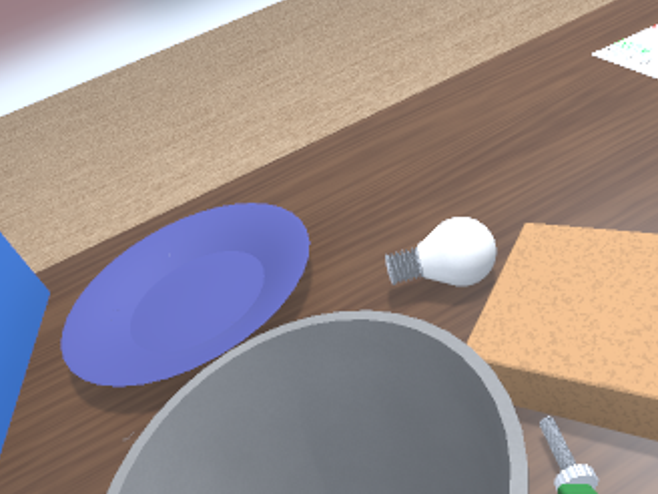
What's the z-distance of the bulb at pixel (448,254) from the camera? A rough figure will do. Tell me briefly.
Roughly 28 cm from the viewpoint.
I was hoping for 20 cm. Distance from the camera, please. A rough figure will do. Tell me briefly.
The camera is 28 cm from the bulb at pixel (448,254).
